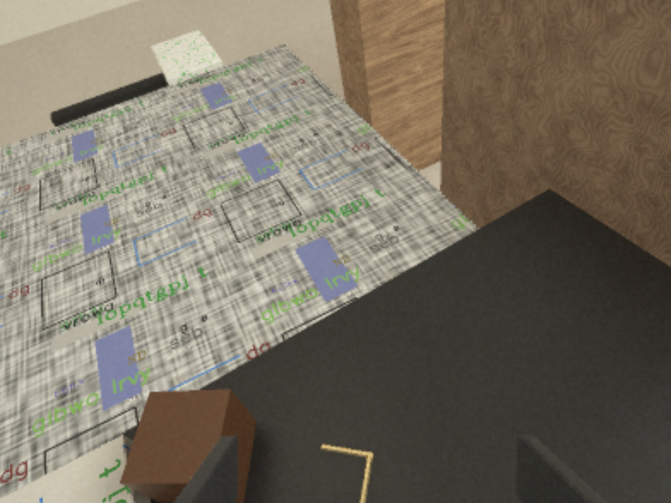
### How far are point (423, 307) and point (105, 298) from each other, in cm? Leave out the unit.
24.6

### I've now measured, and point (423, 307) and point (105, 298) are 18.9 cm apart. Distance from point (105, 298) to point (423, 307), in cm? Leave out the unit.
18.9

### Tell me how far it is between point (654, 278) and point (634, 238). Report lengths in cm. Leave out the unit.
23.4

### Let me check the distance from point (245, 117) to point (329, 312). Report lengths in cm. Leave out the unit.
22.1

